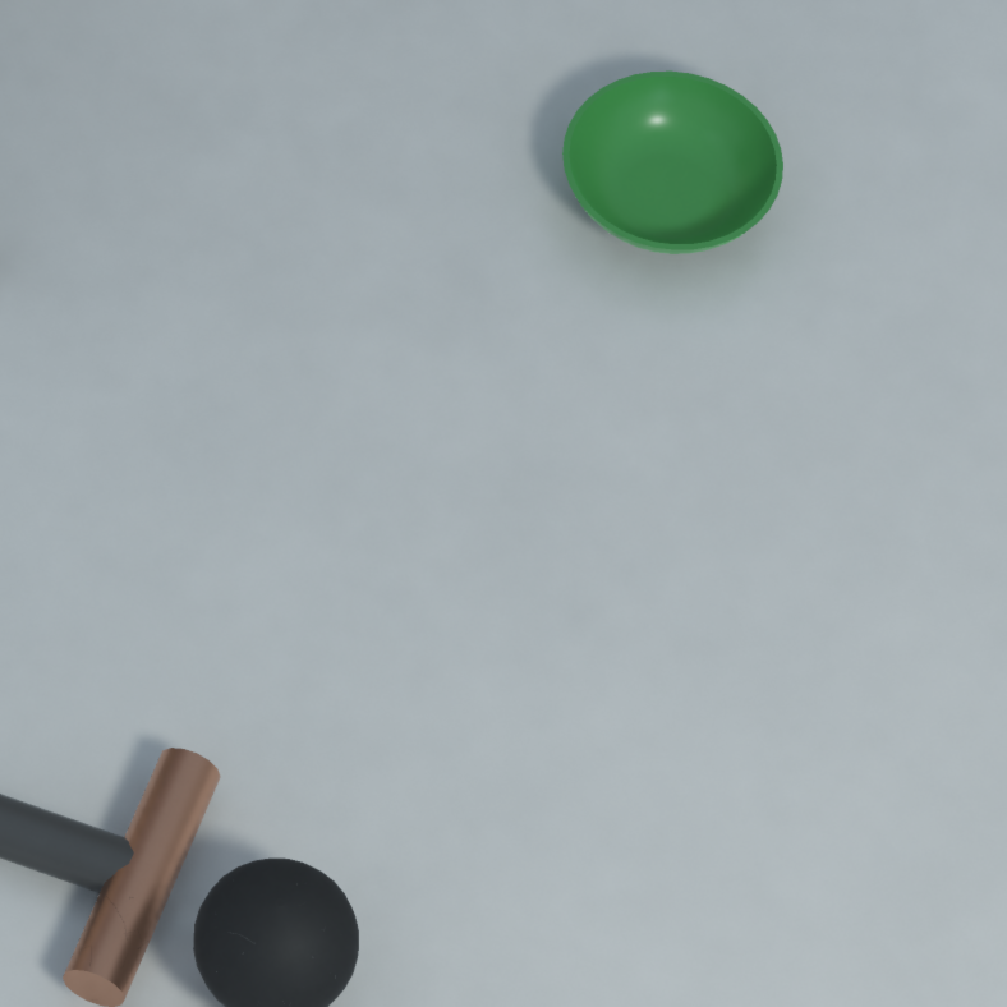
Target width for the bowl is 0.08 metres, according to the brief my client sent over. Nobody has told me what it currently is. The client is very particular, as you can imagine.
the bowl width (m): 0.1
